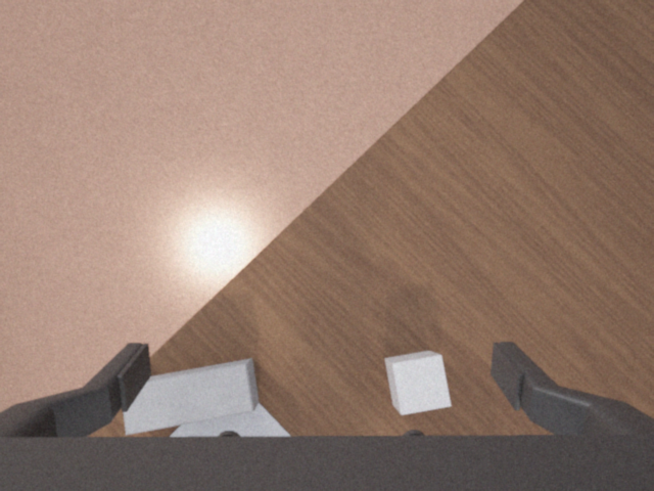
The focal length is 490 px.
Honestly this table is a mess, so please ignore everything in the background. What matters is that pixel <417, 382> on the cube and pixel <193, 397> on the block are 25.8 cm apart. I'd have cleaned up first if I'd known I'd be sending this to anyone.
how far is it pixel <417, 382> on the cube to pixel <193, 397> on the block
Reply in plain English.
The answer is 25.8 cm.
